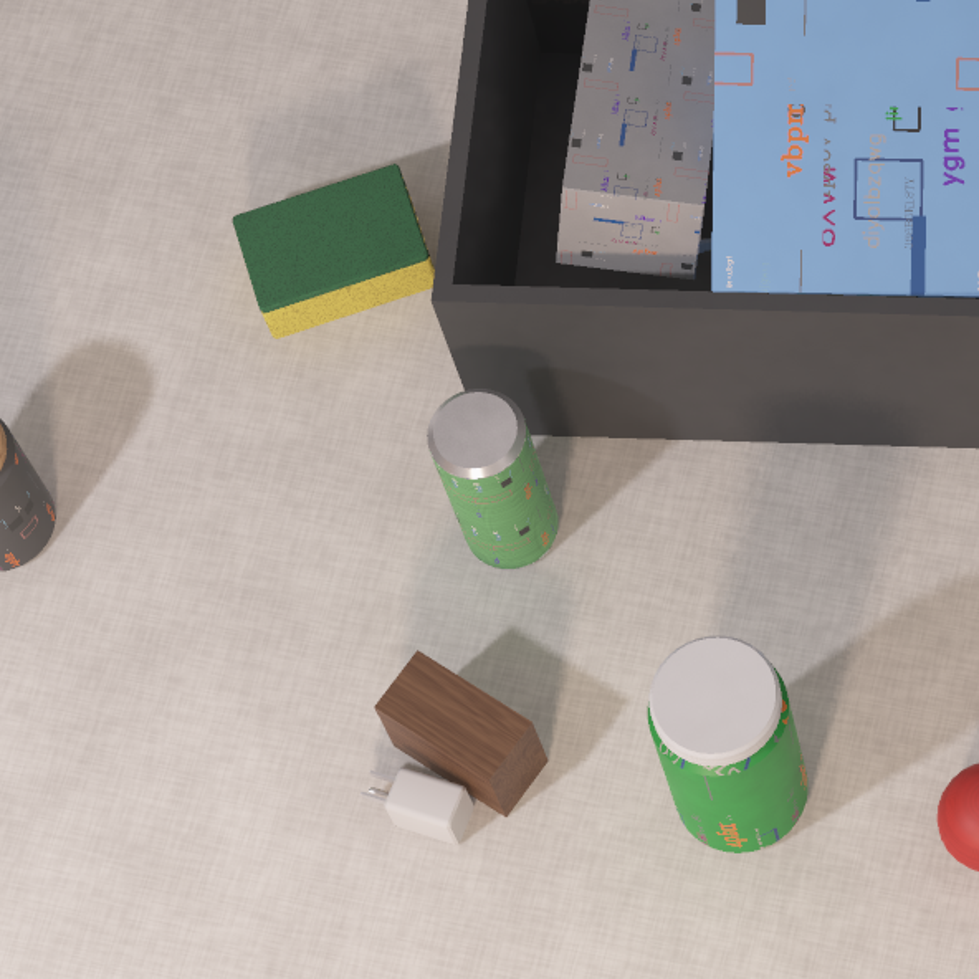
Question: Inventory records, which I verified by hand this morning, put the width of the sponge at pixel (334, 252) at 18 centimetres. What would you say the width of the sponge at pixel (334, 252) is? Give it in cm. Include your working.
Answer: Physical span = 18.0 cm, as given
So the width is 18.0 cm.
